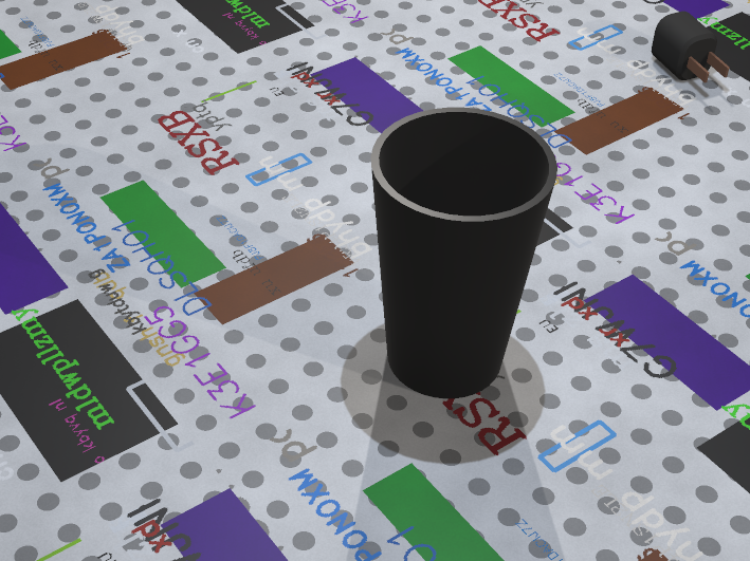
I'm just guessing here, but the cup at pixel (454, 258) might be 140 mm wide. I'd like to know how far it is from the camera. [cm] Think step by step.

Physical span: about 5.8 cm
Opposite edges: (379, 253), (533, 253)
Span in the image = 533 - 379 = 154 px
Focal length: about 1320 px
Depth = focal length * physical span / span in the image = 1320 * 5.8 / 154 = 49.7 cm
